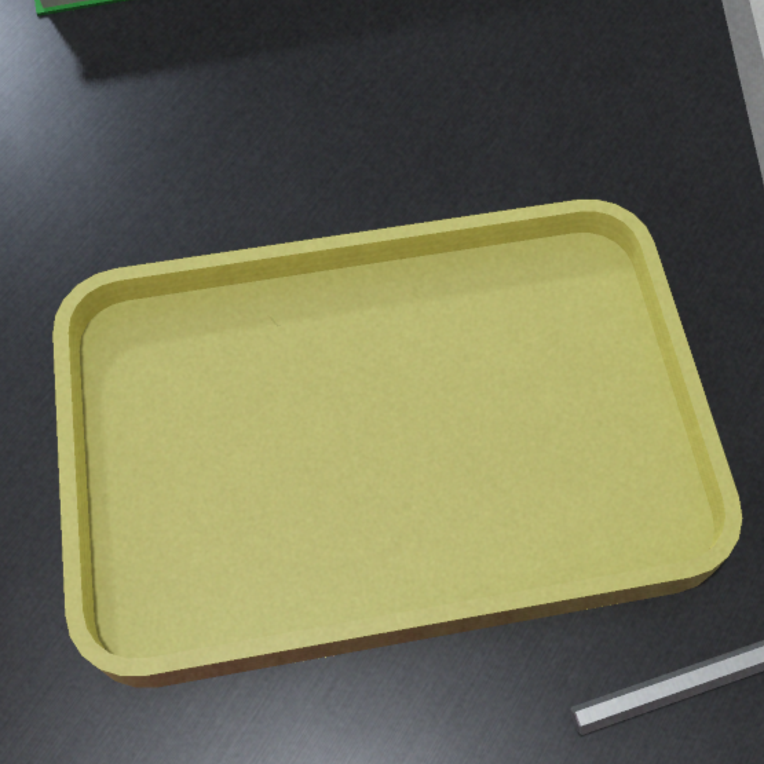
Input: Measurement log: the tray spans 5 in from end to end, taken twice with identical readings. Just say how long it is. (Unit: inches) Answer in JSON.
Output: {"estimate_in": 5}
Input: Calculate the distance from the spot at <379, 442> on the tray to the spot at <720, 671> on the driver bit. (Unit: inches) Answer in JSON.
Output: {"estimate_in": 3.1}
